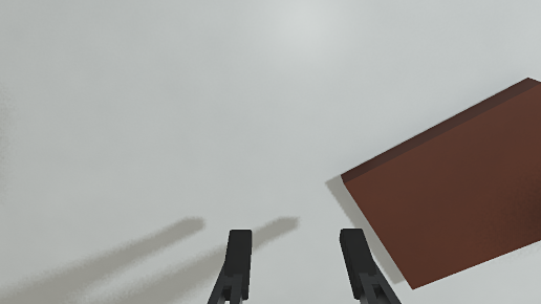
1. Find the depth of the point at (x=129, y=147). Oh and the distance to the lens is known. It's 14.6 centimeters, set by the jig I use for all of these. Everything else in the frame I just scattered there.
14.6 centimeters
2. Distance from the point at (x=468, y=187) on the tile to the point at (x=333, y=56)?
Around 8.9 centimeters
